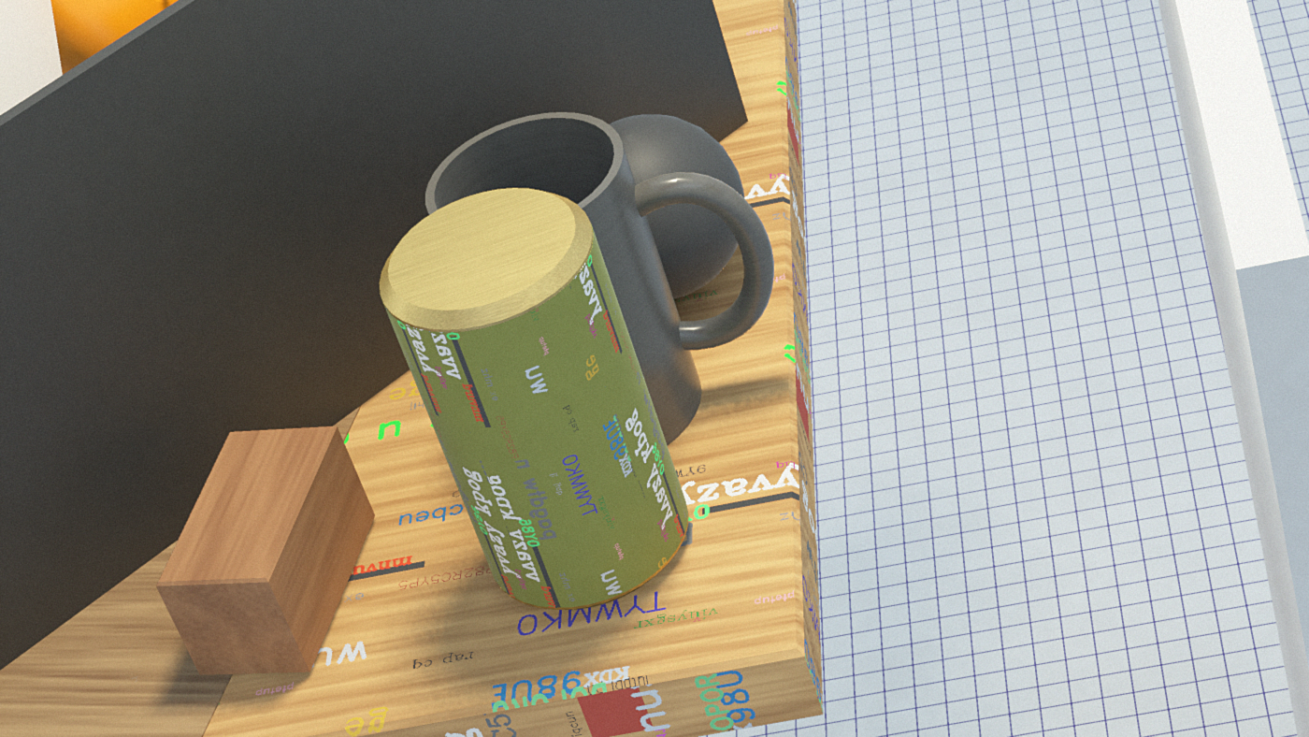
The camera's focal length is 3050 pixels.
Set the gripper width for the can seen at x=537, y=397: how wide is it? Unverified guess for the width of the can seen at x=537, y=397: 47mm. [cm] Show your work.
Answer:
Depth ≈ 92.0 cm
Endpoints: (438, 439), (636, 360)
Size in pixels = √((636 - 438)² + (439 - 360)²) = 213 px
True size = depth × size in pixels / focal length = 92.0 × 213 / 3050 = 6.4 cm
